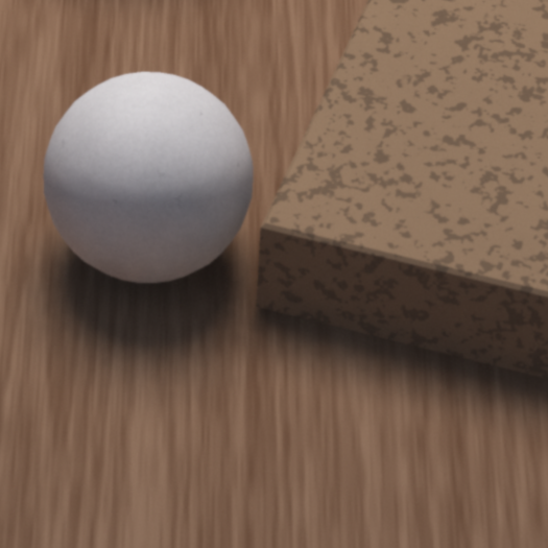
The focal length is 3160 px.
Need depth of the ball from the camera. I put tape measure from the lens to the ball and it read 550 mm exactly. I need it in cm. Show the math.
Distance from the camera = 55.0 cm (your figure)
No estimate is needed, so the answer is 55.0 cm.
